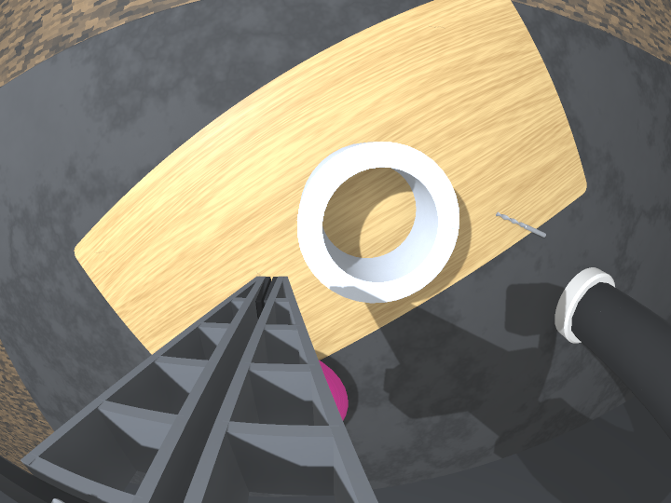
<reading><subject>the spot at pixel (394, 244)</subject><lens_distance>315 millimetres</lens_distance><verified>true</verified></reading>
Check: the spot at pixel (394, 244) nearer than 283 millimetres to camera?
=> no
